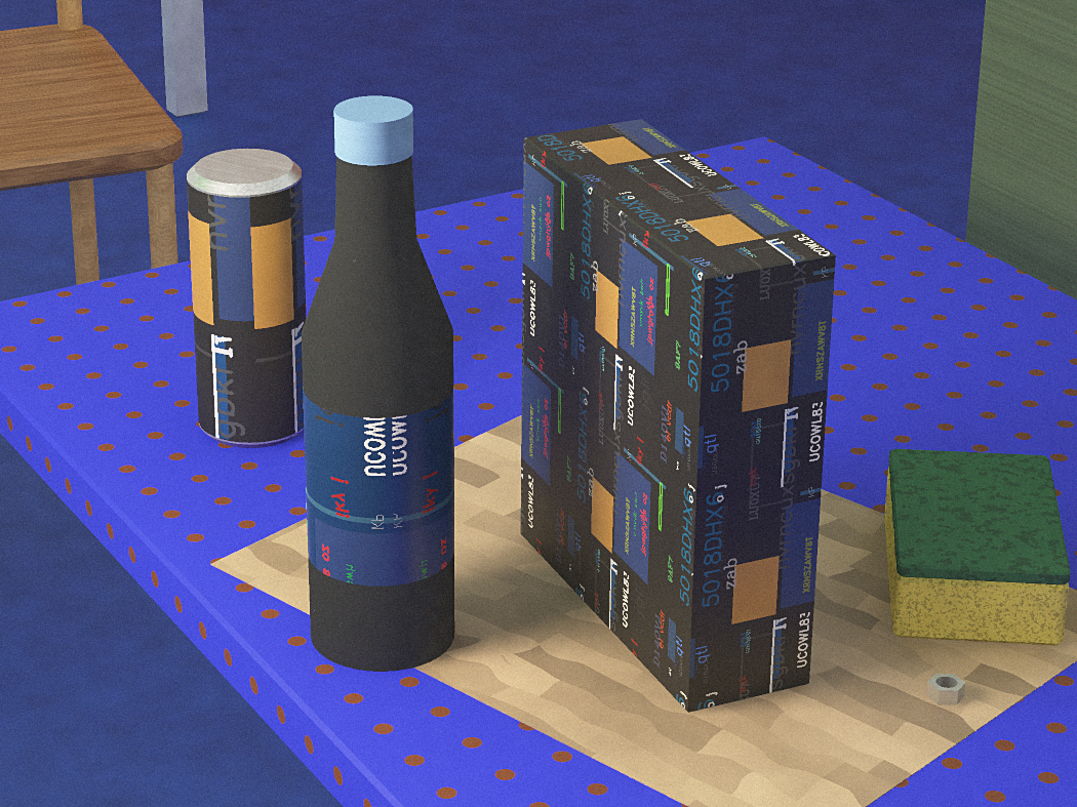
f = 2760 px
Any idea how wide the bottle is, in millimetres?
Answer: 59
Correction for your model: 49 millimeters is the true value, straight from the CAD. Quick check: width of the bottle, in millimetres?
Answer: 49
